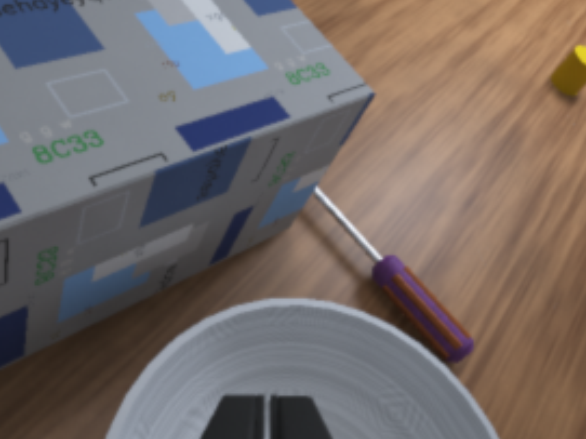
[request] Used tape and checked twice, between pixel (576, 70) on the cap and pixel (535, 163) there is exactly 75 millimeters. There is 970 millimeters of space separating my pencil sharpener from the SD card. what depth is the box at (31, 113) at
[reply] 134 millimeters
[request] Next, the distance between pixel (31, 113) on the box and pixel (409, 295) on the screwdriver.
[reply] 140 millimeters
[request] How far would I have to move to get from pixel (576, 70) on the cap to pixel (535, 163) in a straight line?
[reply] 75 millimeters
